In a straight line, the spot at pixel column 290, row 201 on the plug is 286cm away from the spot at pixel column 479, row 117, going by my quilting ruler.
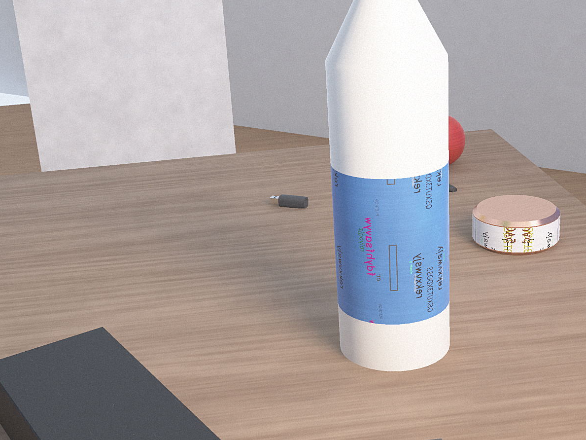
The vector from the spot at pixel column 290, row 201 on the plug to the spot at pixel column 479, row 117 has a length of 286cm.
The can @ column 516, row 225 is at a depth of 89cm.
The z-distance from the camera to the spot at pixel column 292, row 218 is 103cm.
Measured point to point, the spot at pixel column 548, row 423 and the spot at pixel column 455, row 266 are 27cm apart.
